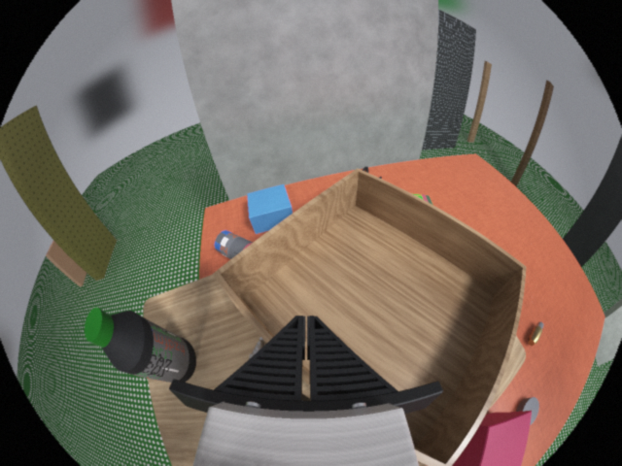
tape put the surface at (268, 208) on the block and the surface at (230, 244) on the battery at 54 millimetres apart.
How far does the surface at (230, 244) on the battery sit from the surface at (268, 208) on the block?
It's 54 millimetres, as stated.

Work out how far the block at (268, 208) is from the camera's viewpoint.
It's 206 millimetres away.

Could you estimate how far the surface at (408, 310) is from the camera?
The depth is 148 millimetres.

